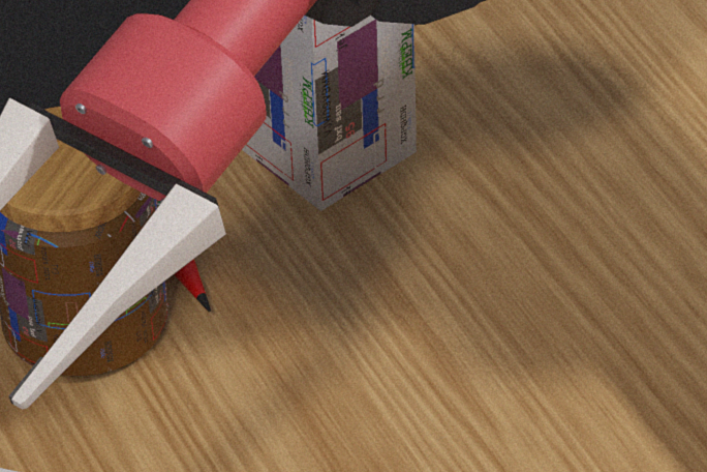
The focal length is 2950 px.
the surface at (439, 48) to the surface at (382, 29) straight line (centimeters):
14.8
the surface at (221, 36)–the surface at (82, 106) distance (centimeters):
6.5
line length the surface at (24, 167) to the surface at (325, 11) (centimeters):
15.5
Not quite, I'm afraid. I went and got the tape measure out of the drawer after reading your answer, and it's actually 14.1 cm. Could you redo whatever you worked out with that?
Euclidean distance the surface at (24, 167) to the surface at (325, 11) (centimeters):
14.1
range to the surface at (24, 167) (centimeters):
109.6
